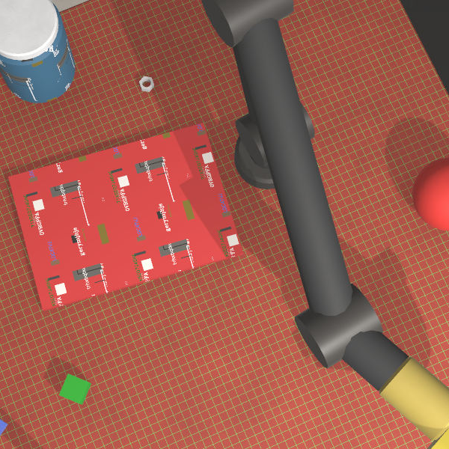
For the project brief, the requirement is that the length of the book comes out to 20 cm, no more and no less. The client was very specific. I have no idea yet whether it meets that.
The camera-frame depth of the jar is 104.6 cm.
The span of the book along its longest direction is 24.1 cm.
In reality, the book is 16.5 cm wide.
